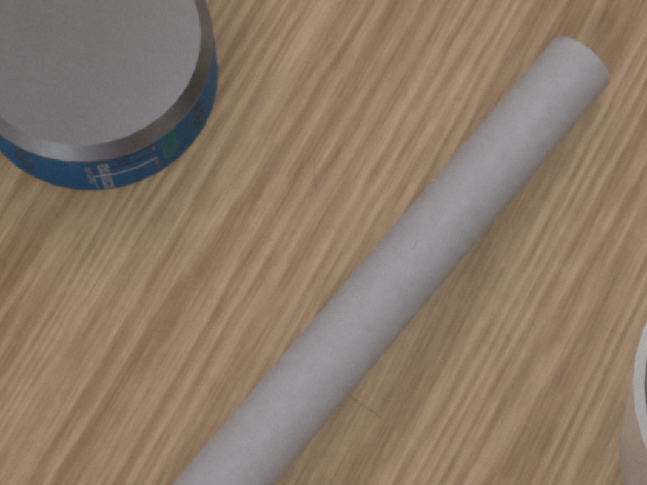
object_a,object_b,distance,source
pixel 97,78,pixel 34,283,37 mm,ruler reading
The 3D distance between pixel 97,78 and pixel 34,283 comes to 37 mm.
